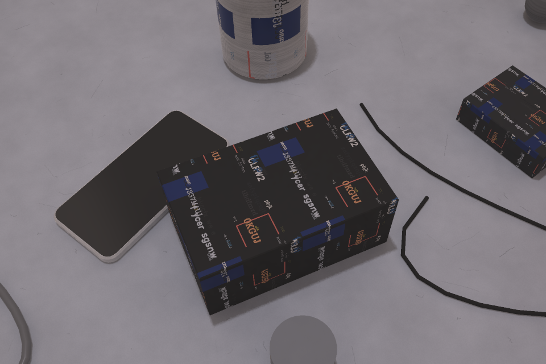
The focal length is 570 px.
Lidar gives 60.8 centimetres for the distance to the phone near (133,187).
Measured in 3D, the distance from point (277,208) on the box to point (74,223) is 22.1 centimetres.
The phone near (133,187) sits 60.8 centimetres from the camera.
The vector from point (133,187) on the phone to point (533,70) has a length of 50.5 centimetres.
